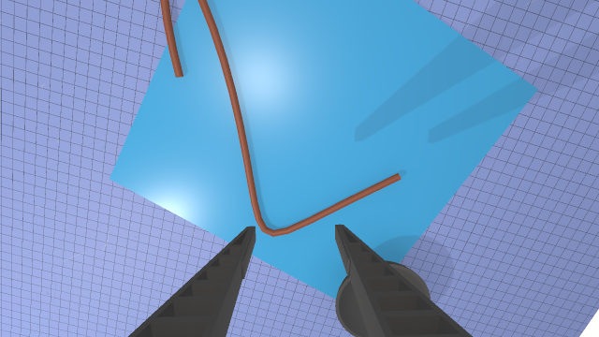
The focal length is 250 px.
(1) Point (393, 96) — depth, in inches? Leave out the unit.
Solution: 8
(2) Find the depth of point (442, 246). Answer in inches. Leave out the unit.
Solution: 10
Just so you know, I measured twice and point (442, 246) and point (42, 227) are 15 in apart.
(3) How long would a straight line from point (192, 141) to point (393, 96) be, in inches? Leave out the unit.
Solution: 7
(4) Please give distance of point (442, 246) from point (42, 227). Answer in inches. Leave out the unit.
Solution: 15
